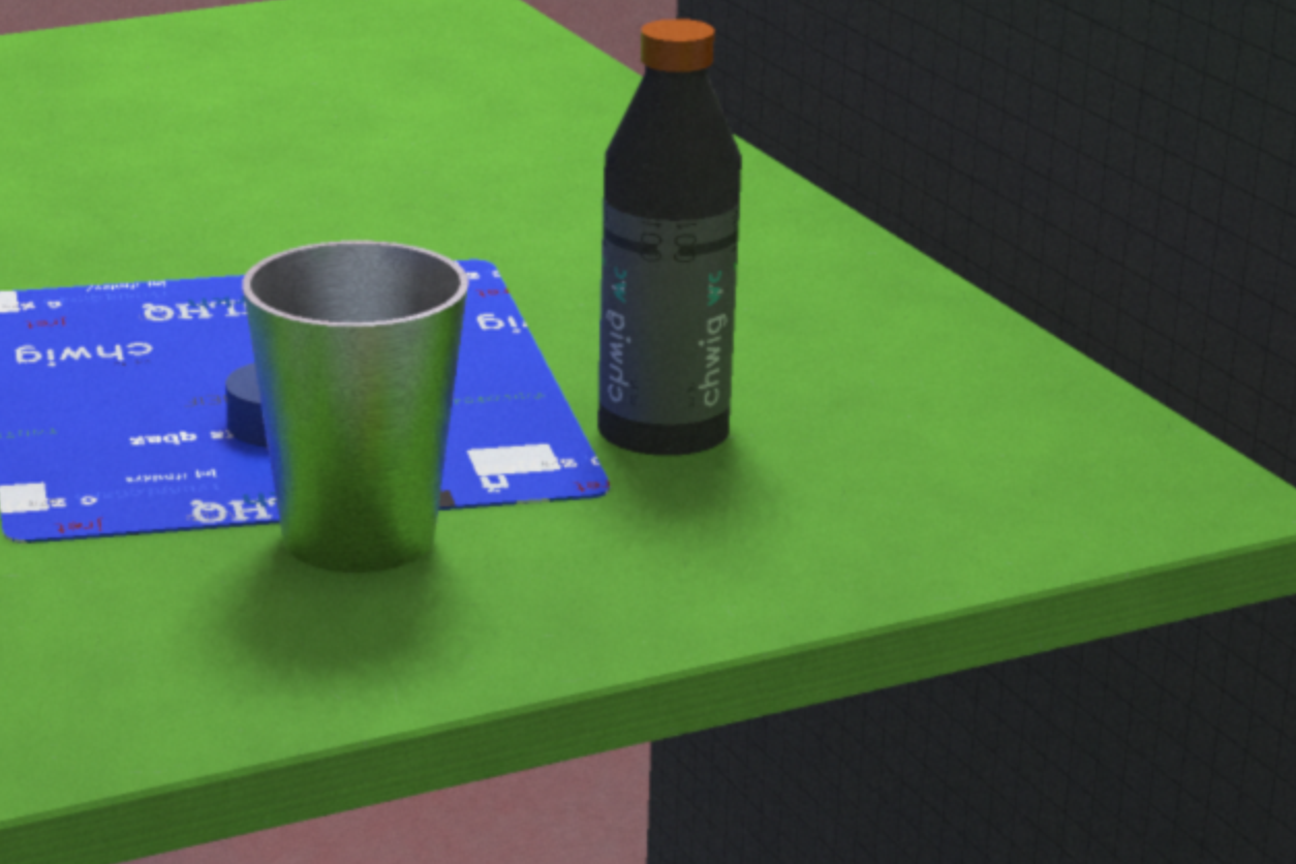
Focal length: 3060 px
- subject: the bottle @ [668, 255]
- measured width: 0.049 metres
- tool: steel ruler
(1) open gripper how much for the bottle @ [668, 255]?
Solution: 0.049 metres
